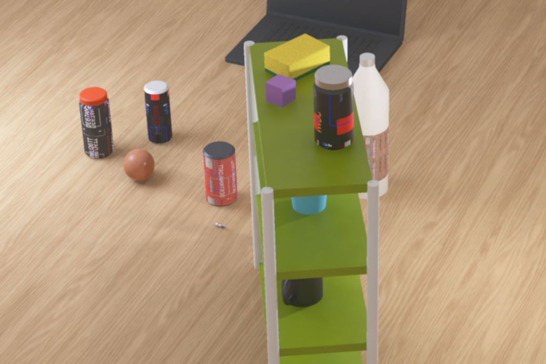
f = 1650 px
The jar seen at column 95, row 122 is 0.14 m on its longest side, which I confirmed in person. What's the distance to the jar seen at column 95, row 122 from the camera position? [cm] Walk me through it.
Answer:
Real span ≈ 14.0 cm, as given
Opposite edges: (92, 86), (99, 158)
Span in the image = √((99 - 92)² + (158 - 86)²) = 72 px
Depth = focal length × real span / span in the image = 1650 × 14.0 / 72 = 320.8 cm
